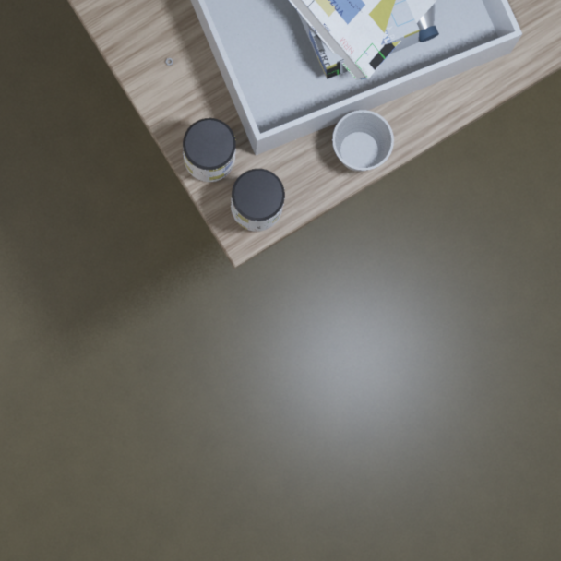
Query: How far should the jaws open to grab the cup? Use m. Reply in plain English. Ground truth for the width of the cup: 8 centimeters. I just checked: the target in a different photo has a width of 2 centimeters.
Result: I'll go with the given 0.08 m.
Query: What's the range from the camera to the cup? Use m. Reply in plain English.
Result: The depth is 2.88 m.
